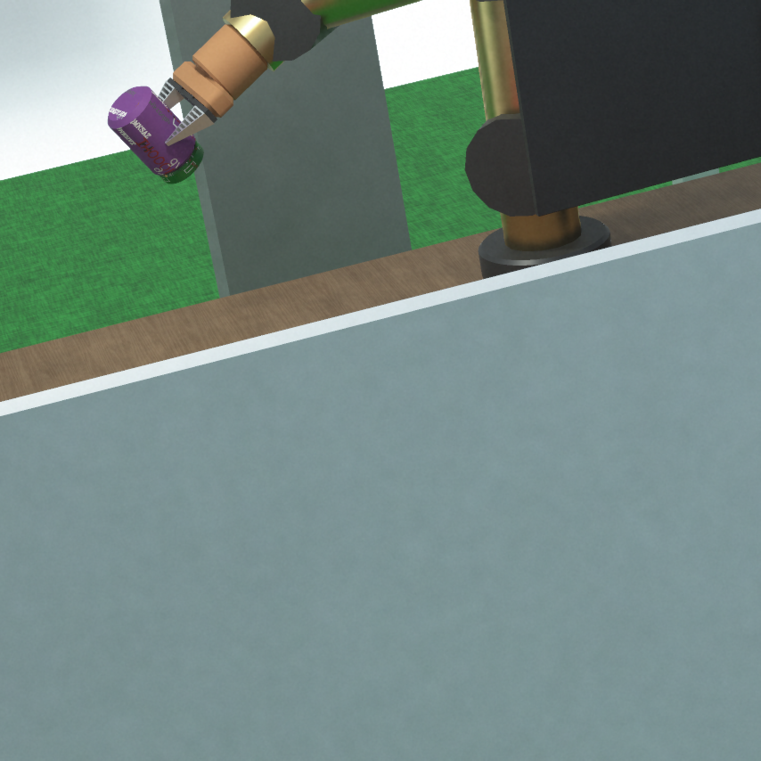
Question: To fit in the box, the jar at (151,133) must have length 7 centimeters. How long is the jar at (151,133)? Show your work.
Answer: Distance ≈ 261.8 cm
Opposite edges: (119, 96), (192, 173)
Span in the image = √((192 − 119)² + (173 − 96)²) = 106 px
Focal length ≈ 2440 px
Real span = distance × span in the image / focal length = 261.8 × 106 / 2440 = 11.4 cm
